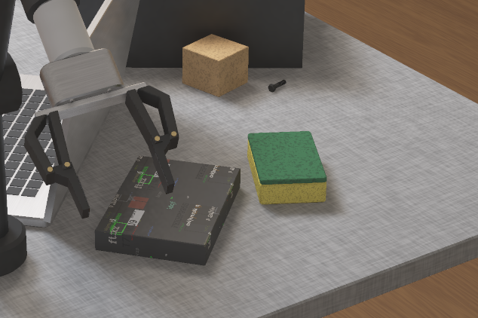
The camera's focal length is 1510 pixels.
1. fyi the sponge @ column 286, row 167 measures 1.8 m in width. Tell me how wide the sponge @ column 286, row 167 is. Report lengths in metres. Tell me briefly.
It looks closer to 0.08 m, so I'd double-check that 1.8 m.
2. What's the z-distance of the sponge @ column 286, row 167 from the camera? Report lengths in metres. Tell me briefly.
I'd say 1.69 m.
